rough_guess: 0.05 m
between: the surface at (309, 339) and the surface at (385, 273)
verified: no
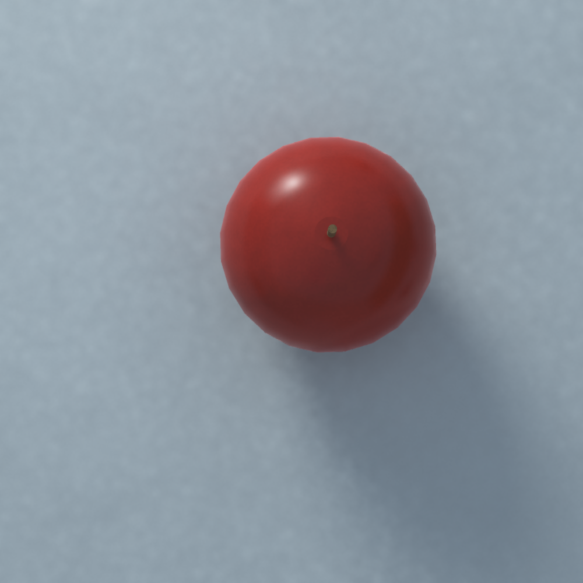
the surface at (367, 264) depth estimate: 0.35 m
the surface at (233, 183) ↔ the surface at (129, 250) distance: 0.04 m
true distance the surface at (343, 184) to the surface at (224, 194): 0.07 m
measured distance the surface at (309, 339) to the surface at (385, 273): 0.03 m
